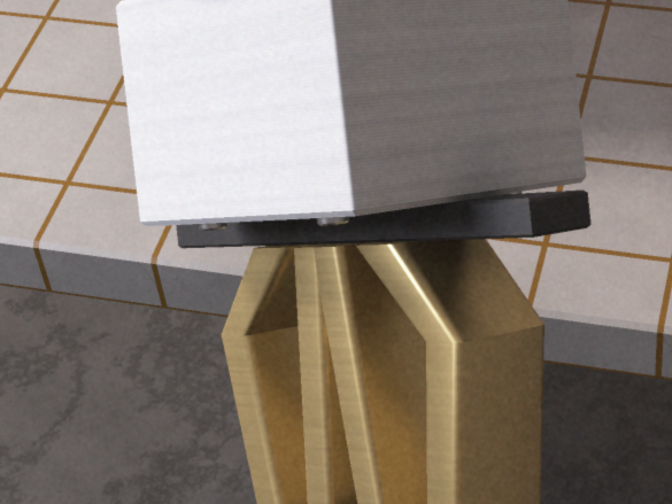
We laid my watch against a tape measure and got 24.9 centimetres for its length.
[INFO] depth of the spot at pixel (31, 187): 71.8 centimetres
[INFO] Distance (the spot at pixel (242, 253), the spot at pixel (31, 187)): 9.7 centimetres
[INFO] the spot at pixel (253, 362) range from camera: 32.4 centimetres
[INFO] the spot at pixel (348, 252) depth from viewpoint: 29.9 centimetres
